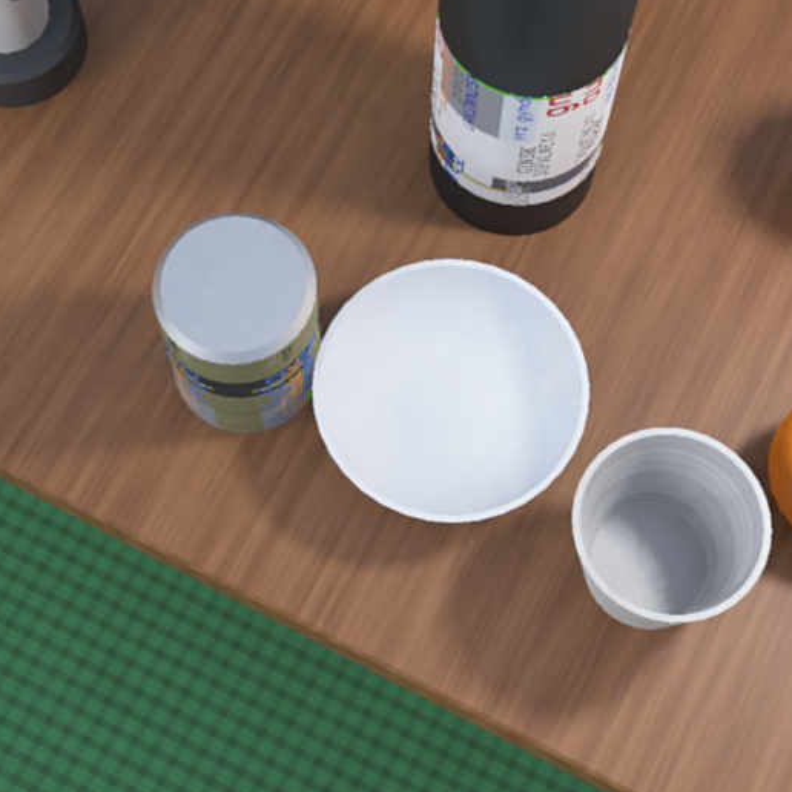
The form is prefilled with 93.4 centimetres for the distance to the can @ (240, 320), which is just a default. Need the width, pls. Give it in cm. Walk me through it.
Depth ≈ 83.8 cm
Edges: (166, 343), (316, 300)
Span in pixels = √((316 − 166)² + (343 − 300)²) = 156 px
Focal length ≈ 1880 px
Physical span = depth × span in pixels ÷ focal length = 83.8 × 156 ÷ 1880 = 7.0 cm
